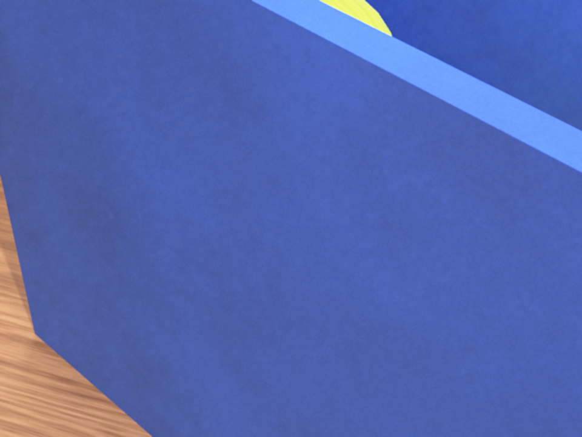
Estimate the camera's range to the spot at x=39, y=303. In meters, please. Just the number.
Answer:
0.35
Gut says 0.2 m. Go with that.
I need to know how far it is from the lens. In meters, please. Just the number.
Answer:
0.35
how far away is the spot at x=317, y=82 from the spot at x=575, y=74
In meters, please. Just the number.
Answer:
0.21
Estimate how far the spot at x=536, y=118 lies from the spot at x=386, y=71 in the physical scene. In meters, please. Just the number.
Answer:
0.03
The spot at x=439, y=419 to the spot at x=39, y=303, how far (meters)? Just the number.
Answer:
0.21
